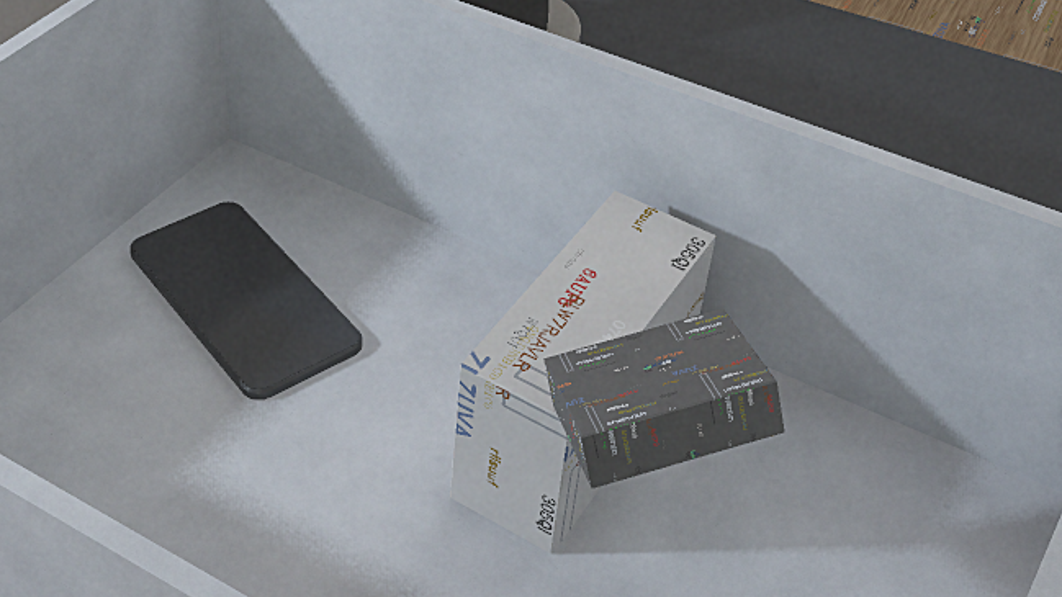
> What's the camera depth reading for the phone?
Around 0.968 metres.
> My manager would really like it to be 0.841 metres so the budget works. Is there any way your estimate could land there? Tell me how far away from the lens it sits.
Around 0.968 metres.
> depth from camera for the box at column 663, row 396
Around 0.718 metres.
